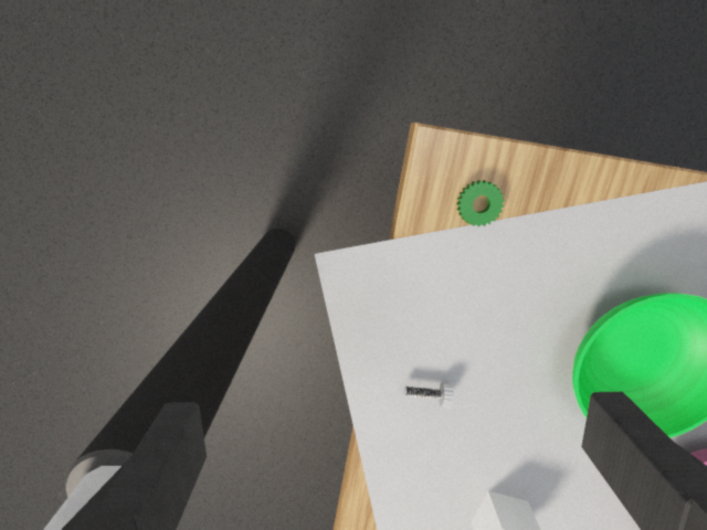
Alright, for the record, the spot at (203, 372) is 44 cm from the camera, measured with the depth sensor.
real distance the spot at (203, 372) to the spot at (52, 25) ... 89.4 cm.
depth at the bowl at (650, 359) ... 31 cm.
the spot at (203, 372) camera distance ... 44 cm.
